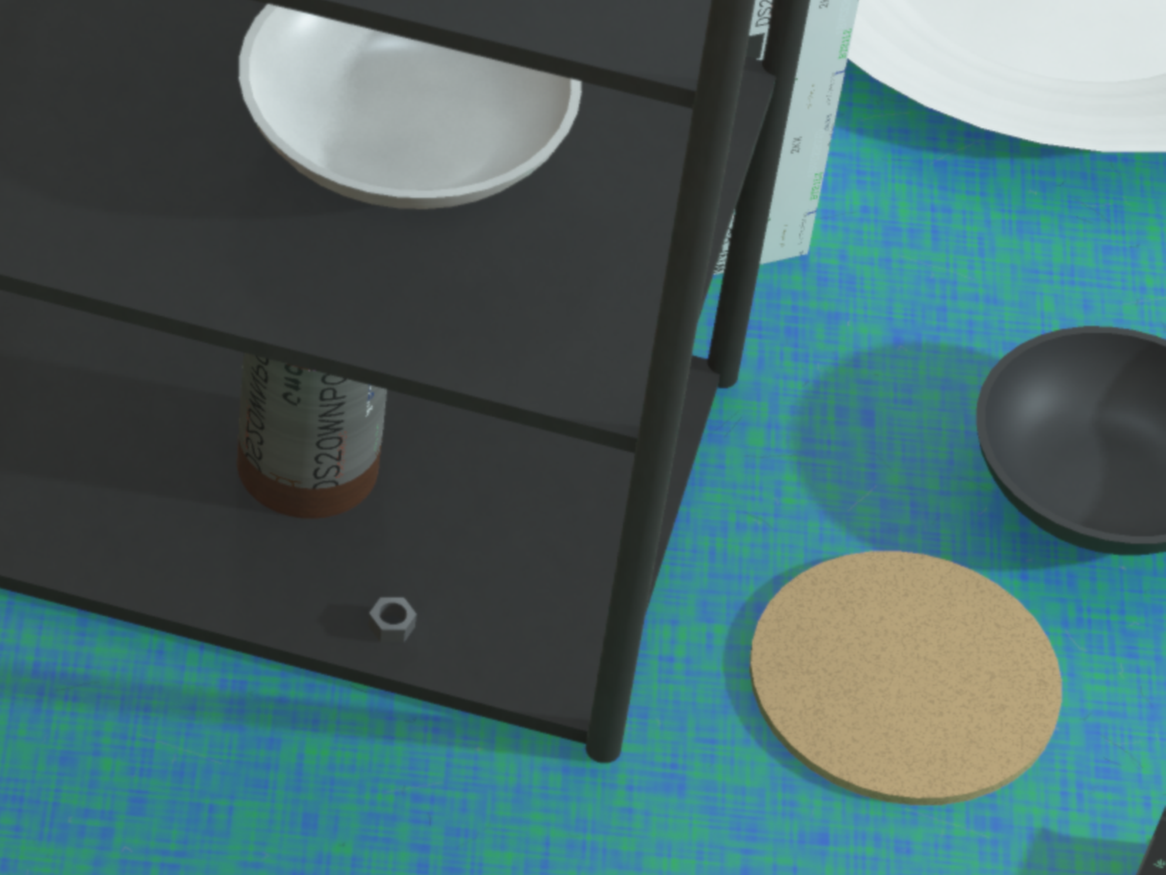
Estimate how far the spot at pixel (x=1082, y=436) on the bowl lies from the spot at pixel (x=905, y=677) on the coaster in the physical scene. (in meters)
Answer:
0.13
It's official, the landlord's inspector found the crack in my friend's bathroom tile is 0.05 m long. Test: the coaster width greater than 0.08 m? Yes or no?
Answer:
yes
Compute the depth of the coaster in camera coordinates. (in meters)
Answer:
1.37
